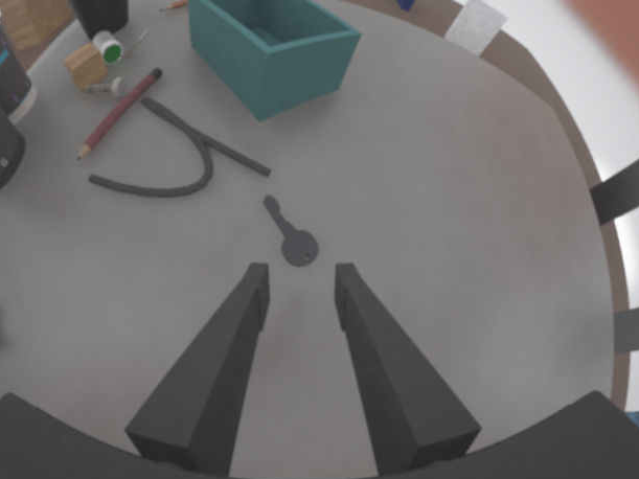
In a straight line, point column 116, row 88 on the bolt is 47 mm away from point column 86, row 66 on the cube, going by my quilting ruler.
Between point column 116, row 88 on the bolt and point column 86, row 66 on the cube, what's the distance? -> The stated value is 47 mm.
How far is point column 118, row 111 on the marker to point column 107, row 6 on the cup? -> I get 151 mm.
